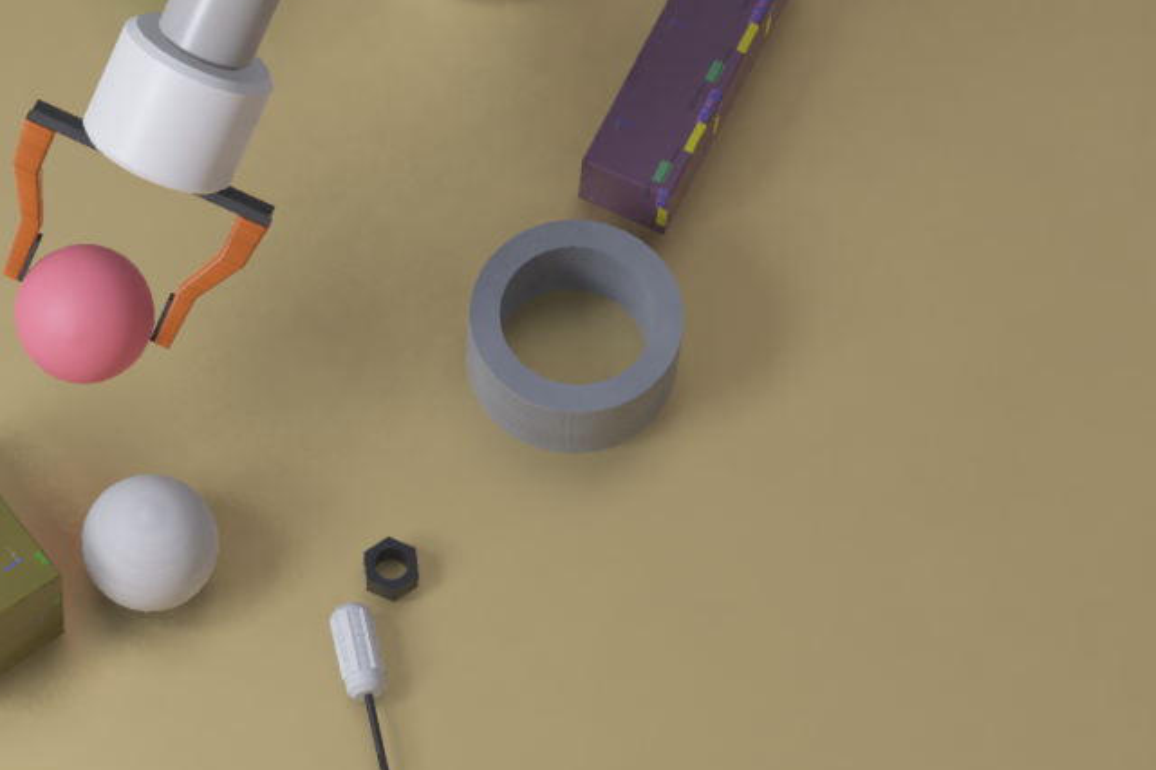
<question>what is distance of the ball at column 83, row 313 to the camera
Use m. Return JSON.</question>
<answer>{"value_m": 3.21}</answer>
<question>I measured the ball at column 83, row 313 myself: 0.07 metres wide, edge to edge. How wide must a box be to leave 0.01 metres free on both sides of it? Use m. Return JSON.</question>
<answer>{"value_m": 0.09}</answer>
